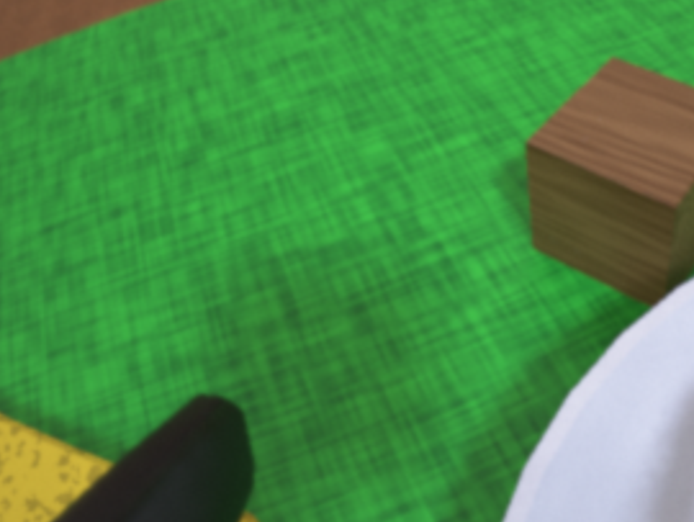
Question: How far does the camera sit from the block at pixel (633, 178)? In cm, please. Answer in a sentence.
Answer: The block at pixel (633, 178) has a depth from the camera of 16.8 centimetres.

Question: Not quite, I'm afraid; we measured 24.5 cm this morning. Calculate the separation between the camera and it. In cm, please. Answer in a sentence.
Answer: Along the camera's viewing axis, the block at pixel (633, 178) is 24.5 centimetres out.

